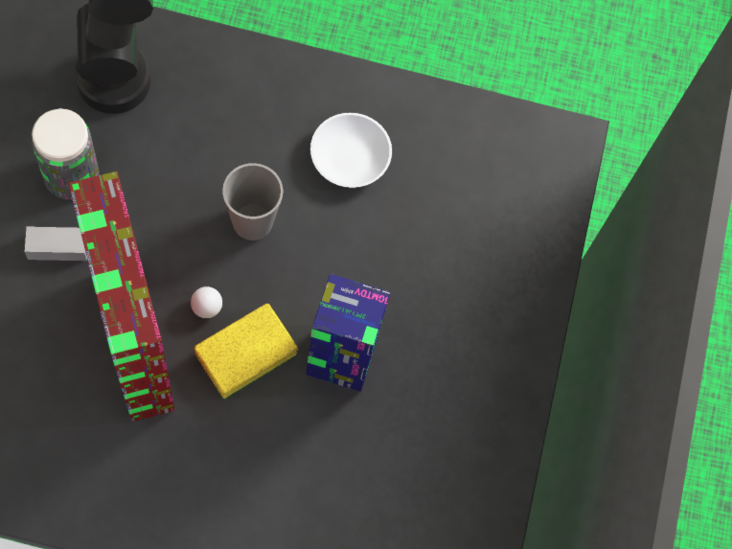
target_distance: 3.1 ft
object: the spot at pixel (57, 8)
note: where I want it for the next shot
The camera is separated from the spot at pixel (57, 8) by 6.6 ft.
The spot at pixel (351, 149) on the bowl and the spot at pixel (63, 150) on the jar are 1.3 ft apart.
